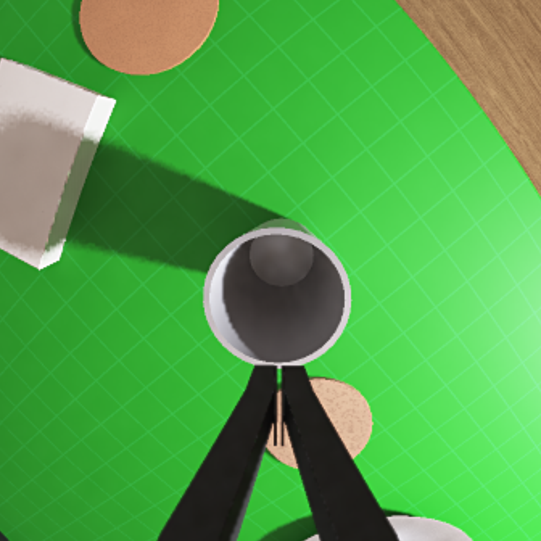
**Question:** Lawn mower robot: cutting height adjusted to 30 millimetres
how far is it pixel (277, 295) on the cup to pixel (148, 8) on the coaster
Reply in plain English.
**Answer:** I'd say 209 millimetres.

